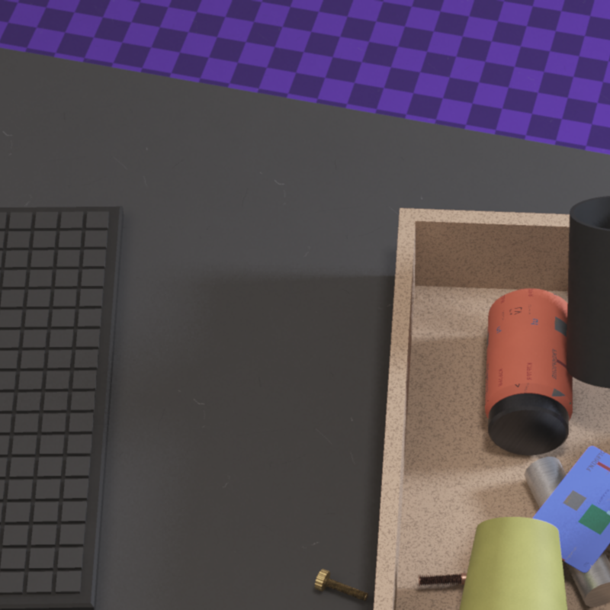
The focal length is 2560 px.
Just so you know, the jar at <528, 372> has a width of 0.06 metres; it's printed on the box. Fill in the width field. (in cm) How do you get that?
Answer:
Actual size ≈ 6.0 cm (given)
So the width is 6.0 cm.
